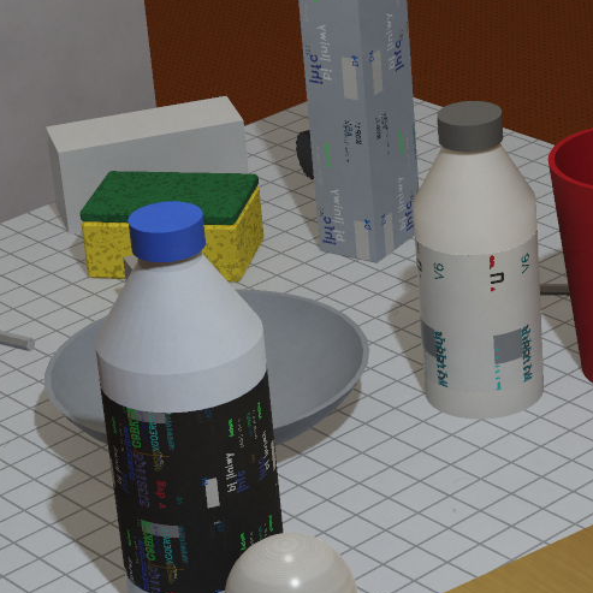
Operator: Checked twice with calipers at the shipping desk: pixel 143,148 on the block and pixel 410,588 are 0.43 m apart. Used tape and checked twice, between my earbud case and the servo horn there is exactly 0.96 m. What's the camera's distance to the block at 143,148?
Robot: 1.428 m.
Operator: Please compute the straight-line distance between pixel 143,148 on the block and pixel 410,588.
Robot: 0.43 m.
